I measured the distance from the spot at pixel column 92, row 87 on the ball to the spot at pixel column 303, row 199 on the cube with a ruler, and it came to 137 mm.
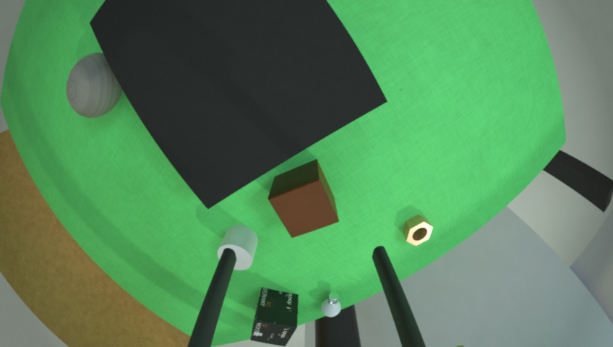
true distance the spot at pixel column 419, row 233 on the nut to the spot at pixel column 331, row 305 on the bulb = 97 mm
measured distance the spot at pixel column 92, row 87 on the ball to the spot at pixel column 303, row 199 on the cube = 137 mm
